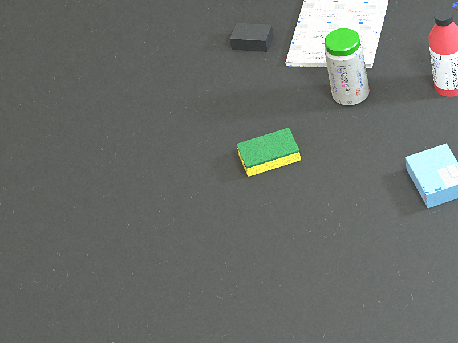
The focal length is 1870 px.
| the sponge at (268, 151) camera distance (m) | 3.03 |
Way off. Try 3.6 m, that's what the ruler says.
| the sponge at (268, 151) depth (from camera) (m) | 3.6 |
